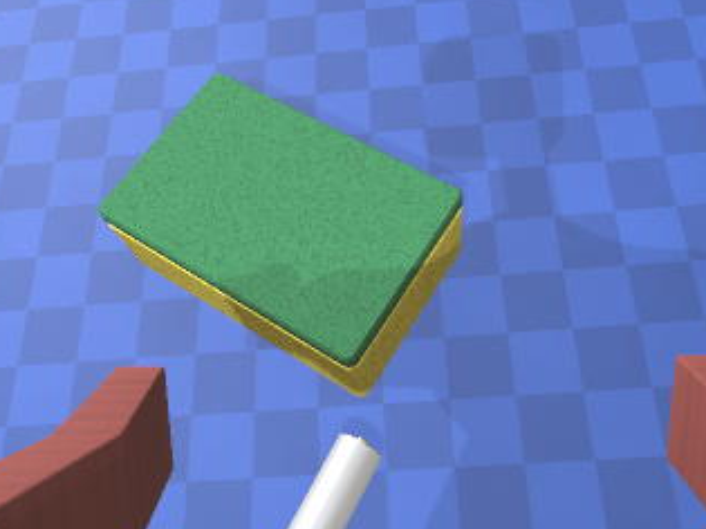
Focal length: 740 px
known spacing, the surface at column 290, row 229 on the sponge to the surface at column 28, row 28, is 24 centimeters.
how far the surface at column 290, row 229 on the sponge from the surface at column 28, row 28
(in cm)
24 centimeters
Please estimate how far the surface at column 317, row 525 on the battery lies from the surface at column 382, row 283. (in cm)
Approx. 9.1 centimeters
